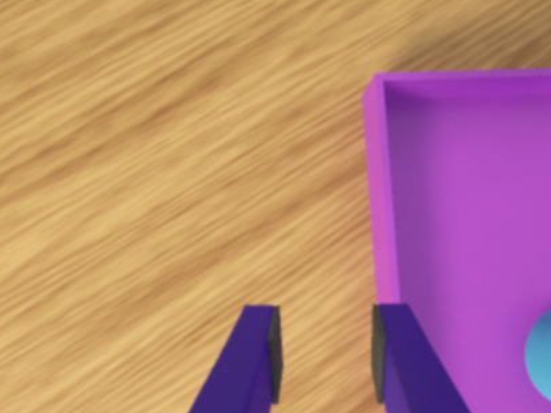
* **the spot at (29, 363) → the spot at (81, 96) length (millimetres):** 138
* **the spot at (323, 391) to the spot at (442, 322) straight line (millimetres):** 74
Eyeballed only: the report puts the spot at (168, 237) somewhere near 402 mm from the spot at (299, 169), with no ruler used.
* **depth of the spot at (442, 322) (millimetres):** 203
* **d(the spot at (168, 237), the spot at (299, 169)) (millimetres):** 78
